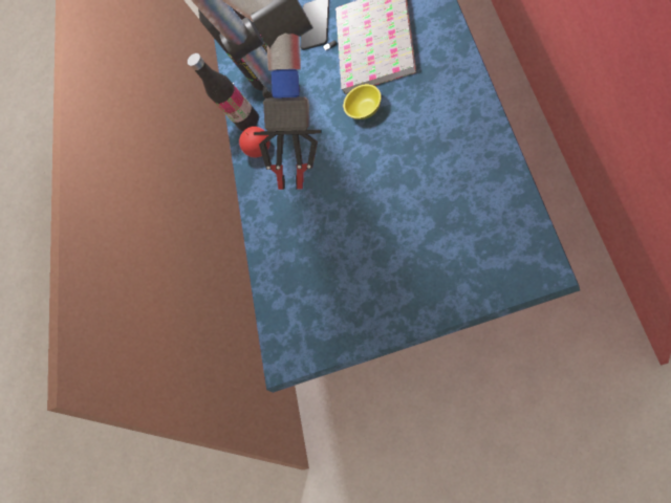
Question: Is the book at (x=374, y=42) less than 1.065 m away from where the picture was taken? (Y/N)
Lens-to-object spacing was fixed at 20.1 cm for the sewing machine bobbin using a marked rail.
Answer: N

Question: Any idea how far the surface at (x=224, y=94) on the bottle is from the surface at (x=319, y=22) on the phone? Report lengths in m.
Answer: 0.331 m

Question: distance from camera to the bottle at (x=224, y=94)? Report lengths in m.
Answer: 1.416 m

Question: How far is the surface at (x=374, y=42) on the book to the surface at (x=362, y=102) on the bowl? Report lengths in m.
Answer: 0.148 m

